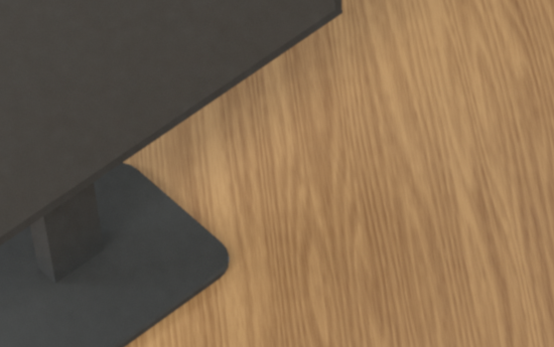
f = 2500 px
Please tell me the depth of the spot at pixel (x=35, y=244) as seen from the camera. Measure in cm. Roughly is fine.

About 219 cm

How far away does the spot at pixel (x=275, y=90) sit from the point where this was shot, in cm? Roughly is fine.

About 235 cm

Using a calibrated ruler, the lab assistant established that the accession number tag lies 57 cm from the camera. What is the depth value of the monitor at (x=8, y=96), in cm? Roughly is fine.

About 199 cm

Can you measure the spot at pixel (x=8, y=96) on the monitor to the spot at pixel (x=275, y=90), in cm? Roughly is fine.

About 42 cm

